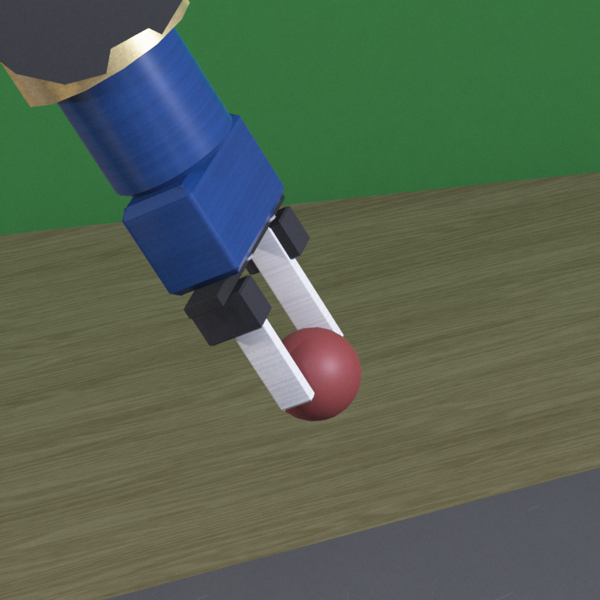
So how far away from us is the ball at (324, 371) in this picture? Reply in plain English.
Seen from the camera, the ball at (324, 371) lies at a depth of 1247mm.

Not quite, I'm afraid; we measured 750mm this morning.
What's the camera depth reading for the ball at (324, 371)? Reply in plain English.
In camera coordinates, the ball at (324, 371) has a depth of 750mm.

